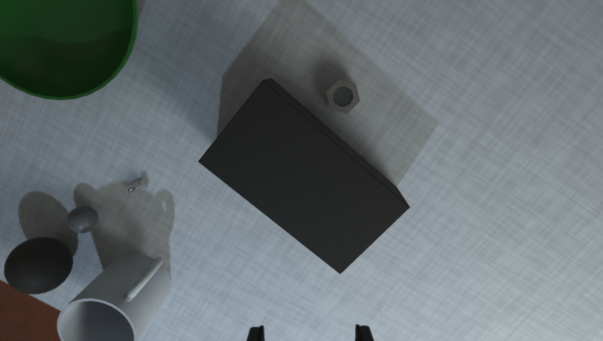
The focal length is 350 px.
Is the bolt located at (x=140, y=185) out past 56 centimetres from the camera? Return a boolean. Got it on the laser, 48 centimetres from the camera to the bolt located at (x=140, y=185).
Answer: False
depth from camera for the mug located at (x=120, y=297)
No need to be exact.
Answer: 44 centimetres
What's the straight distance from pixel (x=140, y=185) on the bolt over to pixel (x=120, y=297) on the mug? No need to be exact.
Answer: 14 centimetres
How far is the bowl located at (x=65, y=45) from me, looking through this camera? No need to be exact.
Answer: 44 centimetres
